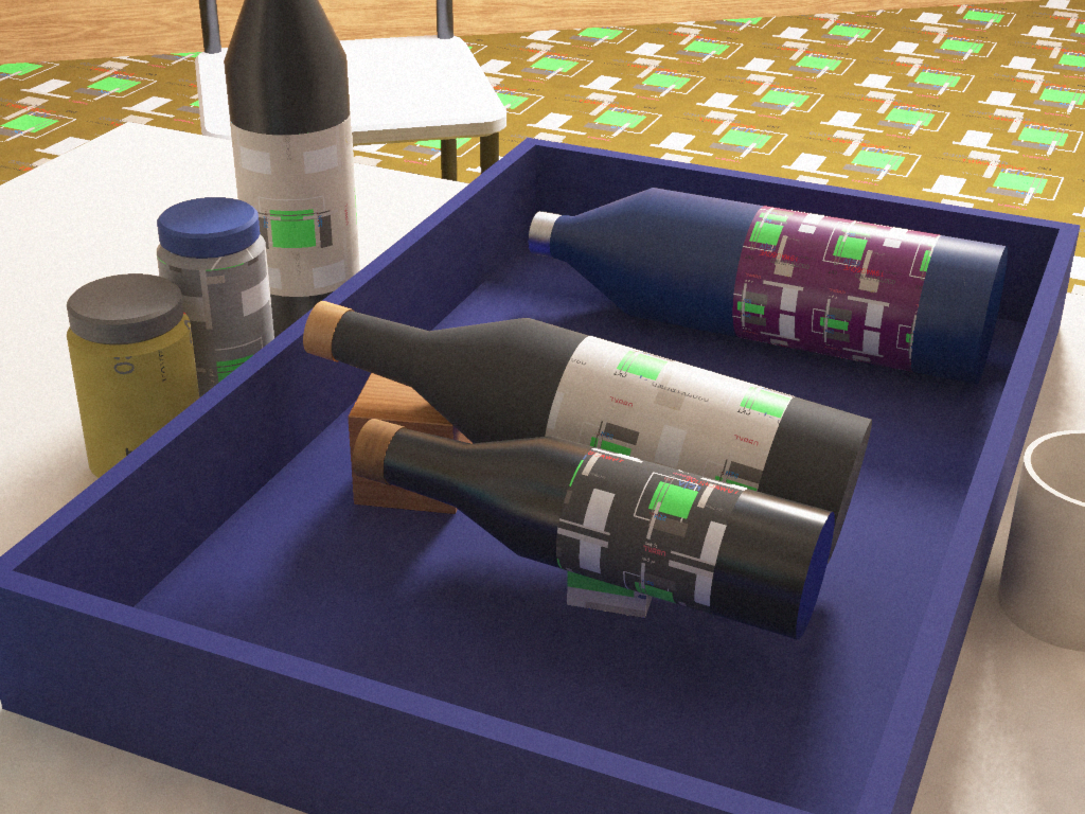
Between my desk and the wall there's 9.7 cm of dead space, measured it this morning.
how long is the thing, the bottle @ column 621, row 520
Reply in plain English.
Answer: around 23.4 cm
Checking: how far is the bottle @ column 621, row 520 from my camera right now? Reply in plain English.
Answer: That's 68.9 cm.
